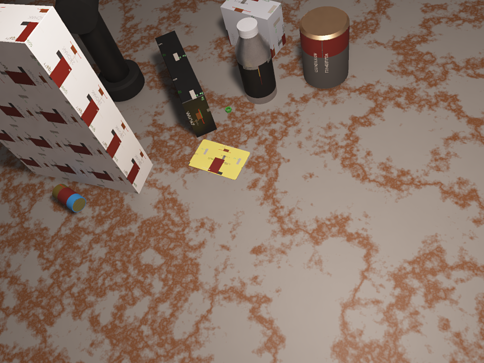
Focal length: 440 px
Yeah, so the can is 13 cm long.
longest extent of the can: 13 cm
